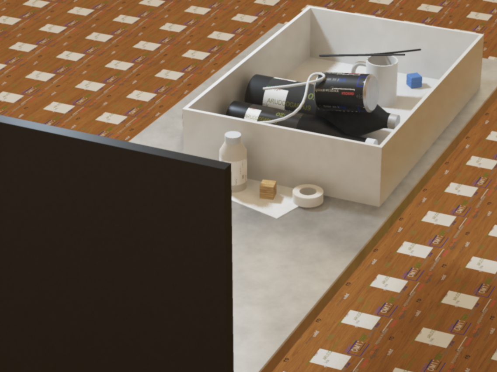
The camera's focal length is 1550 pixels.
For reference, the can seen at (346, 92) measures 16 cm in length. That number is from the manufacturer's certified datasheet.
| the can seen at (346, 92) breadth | 9 cm |
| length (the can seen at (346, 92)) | 16 cm |
